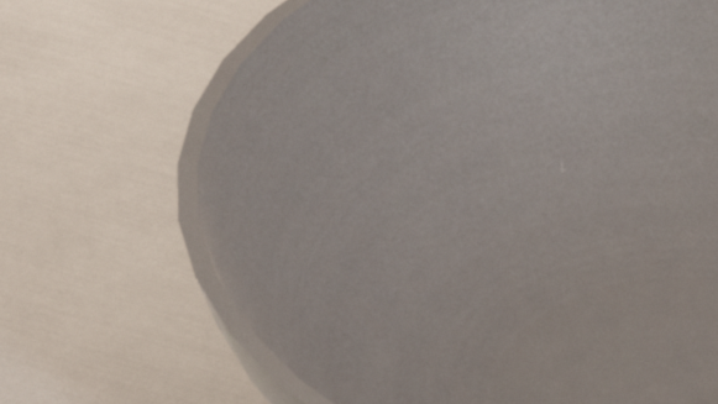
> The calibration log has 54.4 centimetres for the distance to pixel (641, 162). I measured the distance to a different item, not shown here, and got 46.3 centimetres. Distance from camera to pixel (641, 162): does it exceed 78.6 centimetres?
No.
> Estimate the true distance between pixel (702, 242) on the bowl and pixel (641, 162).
Approx. 1.3 centimetres.
